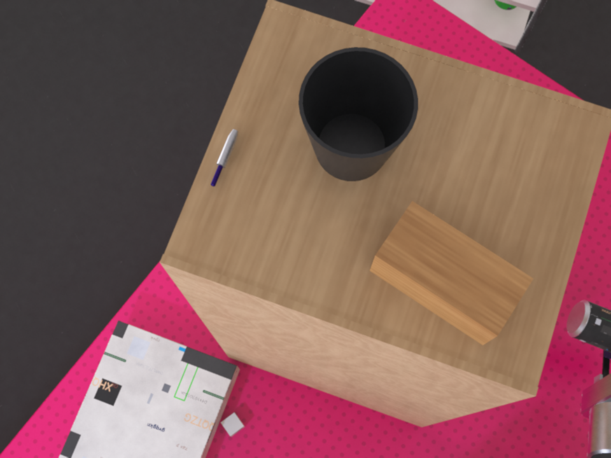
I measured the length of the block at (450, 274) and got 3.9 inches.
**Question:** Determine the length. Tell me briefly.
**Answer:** 3.9 inches.

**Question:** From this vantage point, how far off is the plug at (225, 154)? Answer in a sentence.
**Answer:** It's 26.2 inches away.

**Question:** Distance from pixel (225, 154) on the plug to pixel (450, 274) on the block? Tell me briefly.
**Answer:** 7.7 inches

